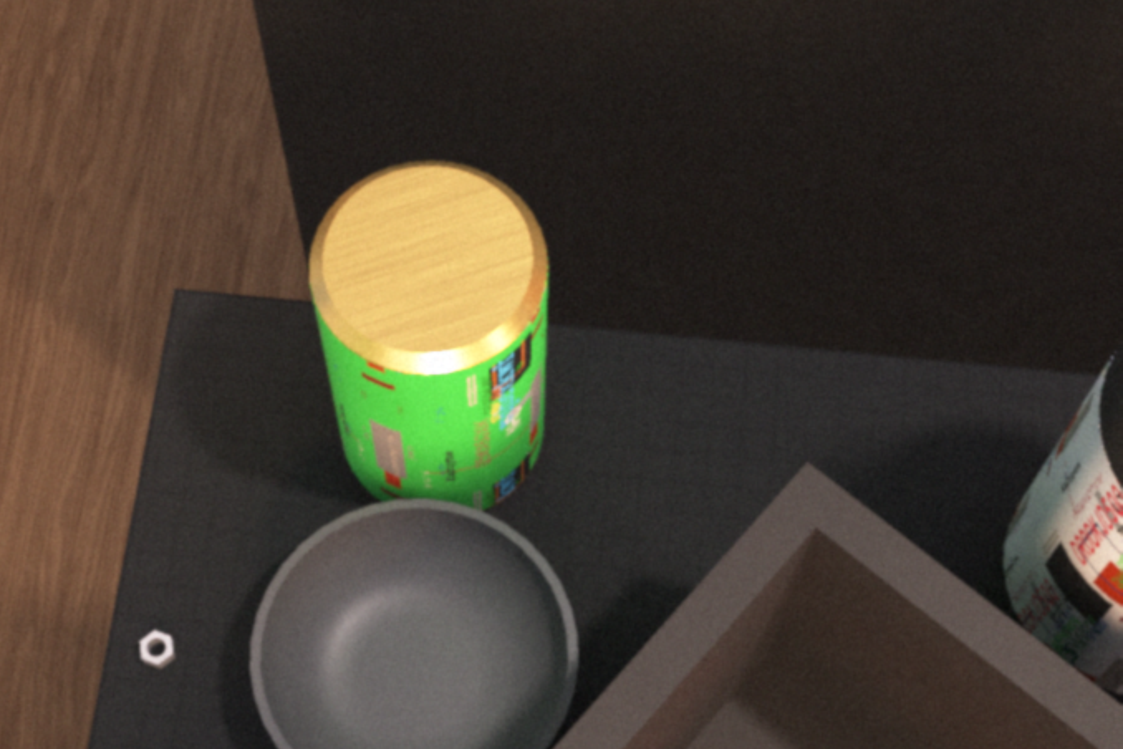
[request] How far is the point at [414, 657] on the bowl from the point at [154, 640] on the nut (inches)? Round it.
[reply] Roughly 3 in.
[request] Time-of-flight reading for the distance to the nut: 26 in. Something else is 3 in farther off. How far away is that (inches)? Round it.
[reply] 29 in.
